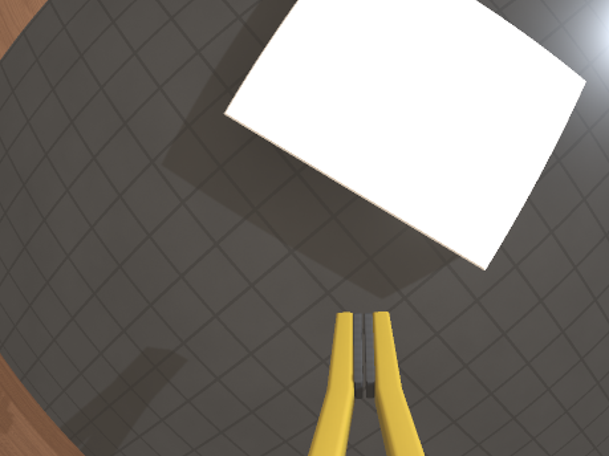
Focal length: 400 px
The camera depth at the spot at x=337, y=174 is 6.2 inches.
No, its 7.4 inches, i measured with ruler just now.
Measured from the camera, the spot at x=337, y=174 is 7.4 inches away.
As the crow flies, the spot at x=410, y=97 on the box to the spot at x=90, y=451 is 14.5 inches.
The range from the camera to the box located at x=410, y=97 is 7.1 inches.
